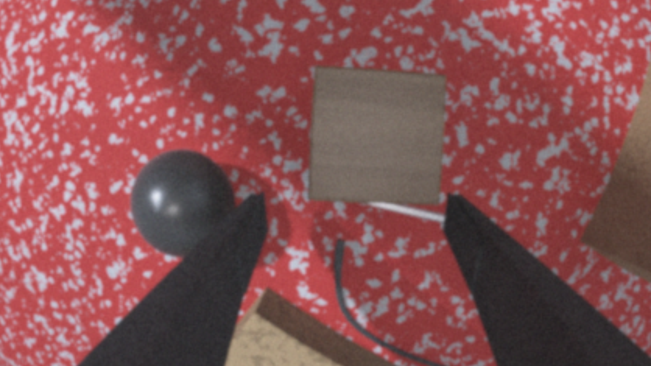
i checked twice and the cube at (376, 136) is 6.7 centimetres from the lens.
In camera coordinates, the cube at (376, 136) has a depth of 6.7 centimetres.
